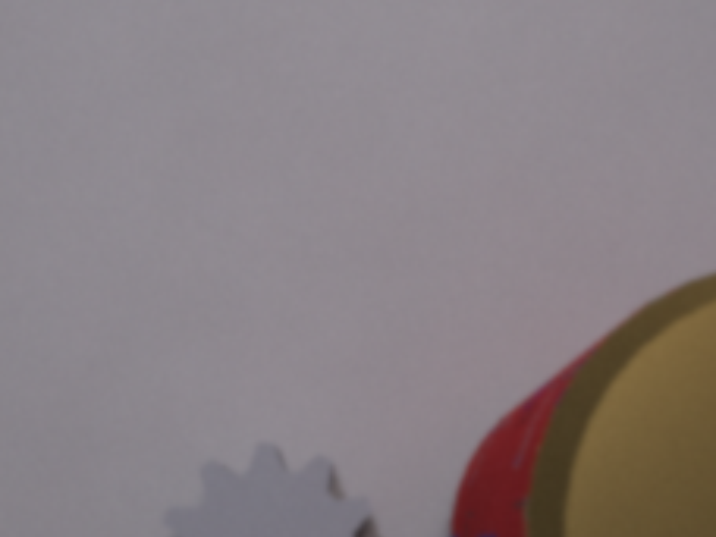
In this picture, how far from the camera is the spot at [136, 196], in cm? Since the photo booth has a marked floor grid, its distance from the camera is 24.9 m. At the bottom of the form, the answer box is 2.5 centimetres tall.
It looks closer to 24.9 centimetres, so I'd double-check that 24.9 m.
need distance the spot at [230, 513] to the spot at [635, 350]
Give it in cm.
around 10.9 centimetres
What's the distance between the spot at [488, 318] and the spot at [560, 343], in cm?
around 1.8 centimetres
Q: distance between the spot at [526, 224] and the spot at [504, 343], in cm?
around 3 centimetres
